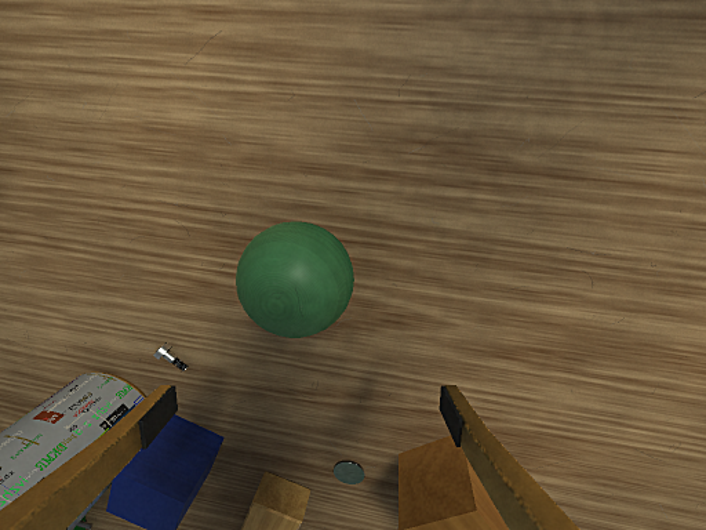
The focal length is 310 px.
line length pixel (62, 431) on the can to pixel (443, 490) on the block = 23.6 centimeters
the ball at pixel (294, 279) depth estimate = 12.6 centimeters
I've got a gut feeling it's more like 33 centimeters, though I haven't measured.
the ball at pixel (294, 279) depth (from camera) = 12.6 centimeters
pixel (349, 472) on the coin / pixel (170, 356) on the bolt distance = 15.8 centimeters
